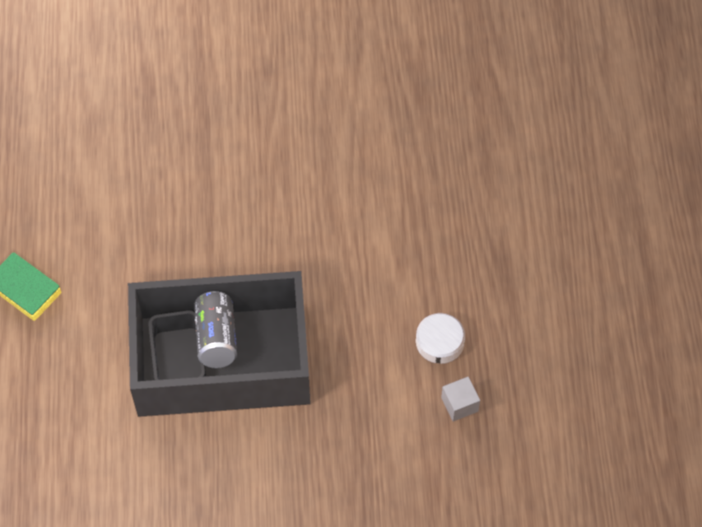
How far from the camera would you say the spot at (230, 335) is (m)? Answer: 2.99 meters
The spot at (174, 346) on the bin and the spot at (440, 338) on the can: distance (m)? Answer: 0.47 meters
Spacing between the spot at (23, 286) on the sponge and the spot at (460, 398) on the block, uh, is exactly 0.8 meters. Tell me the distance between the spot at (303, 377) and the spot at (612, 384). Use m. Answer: 0.55 meters
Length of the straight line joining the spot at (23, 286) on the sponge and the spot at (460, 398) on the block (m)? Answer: 0.8 meters
